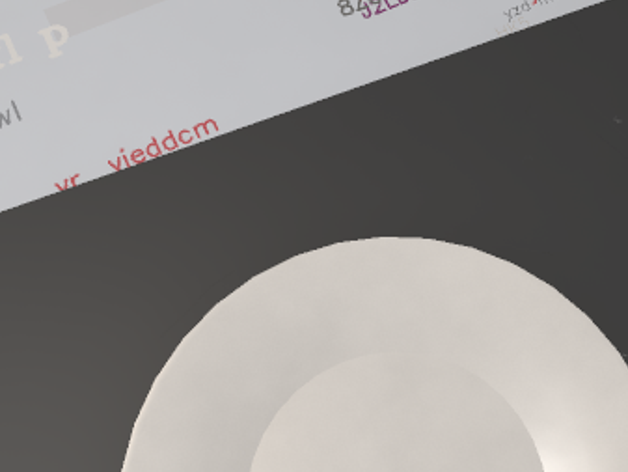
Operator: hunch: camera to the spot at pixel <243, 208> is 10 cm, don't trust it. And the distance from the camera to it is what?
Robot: The spot at pixel <243, 208> sits 32.6 cm from the camera.
